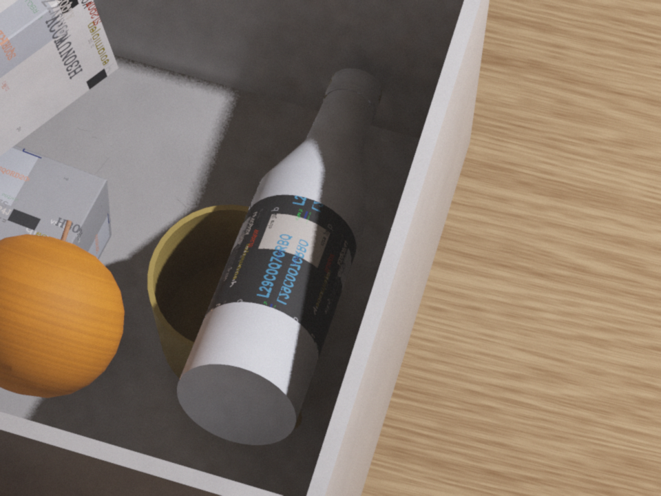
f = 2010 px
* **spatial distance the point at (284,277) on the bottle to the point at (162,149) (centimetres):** 23
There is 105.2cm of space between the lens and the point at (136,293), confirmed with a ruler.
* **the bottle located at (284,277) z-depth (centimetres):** 89.6
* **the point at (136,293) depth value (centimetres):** 105.2
